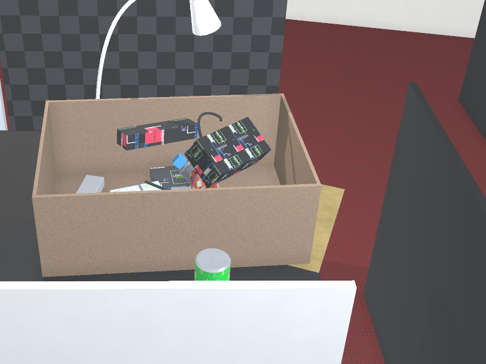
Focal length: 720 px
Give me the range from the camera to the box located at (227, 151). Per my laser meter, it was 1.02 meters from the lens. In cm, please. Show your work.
Depth ~ 102.0 cm (your figure)
Answer: 102.0 cm
